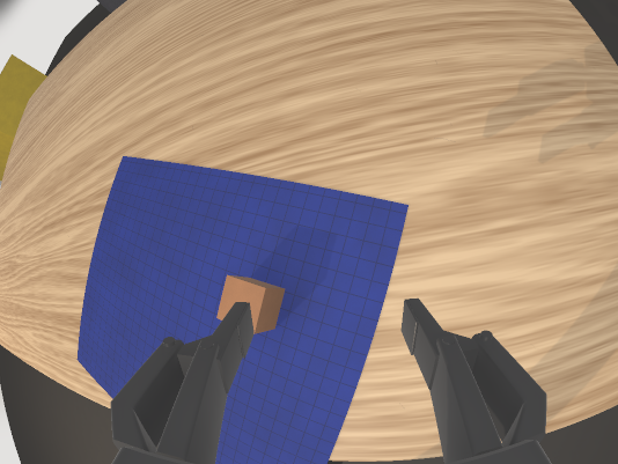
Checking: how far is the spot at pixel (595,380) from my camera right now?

The range from the camera to the spot at pixel (595,380) is 0.142 m.

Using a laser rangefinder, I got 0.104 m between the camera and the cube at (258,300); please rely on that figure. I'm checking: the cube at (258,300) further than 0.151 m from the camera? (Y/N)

N

